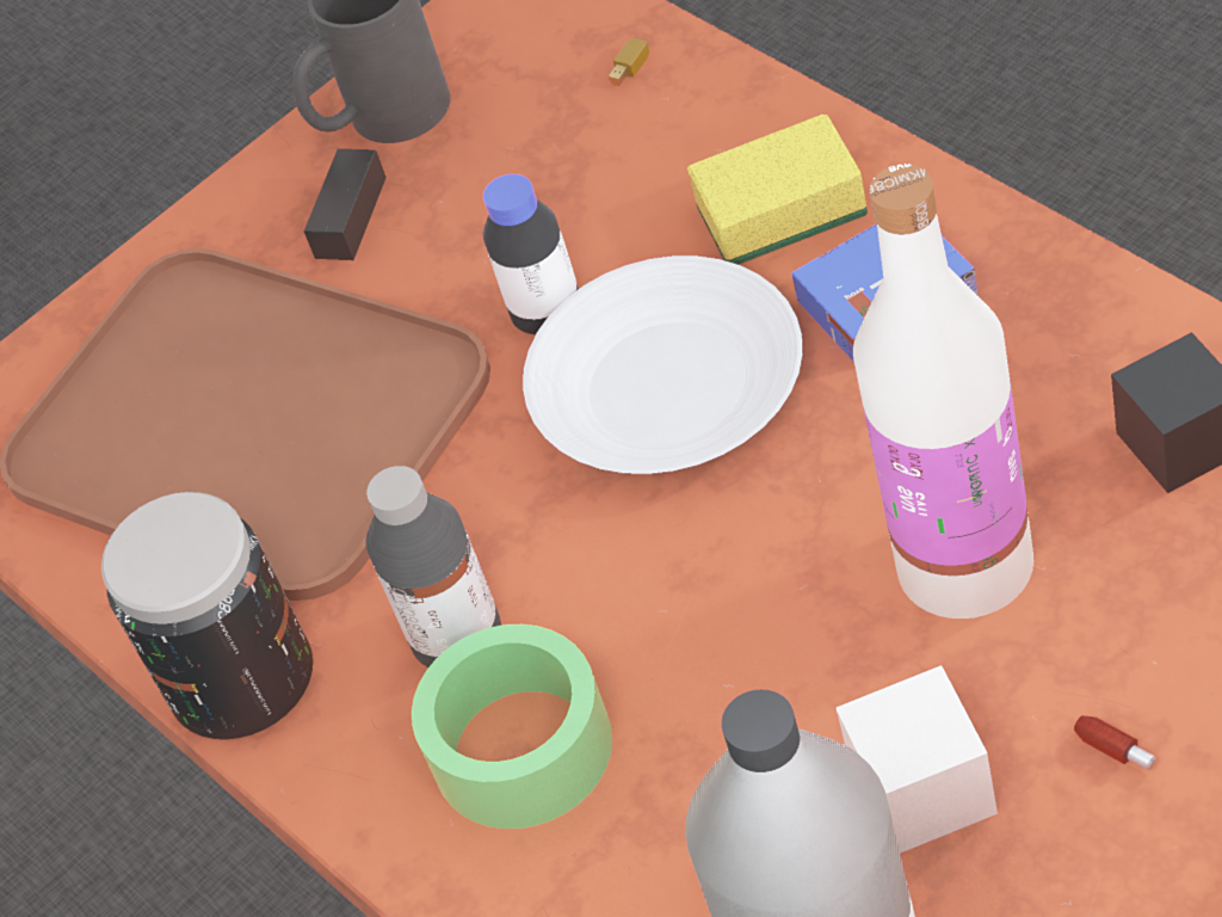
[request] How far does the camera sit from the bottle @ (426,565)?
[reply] 1.47m.
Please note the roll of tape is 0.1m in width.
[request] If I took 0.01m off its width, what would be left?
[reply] 0.09m.
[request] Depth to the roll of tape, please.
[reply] 1.53m.
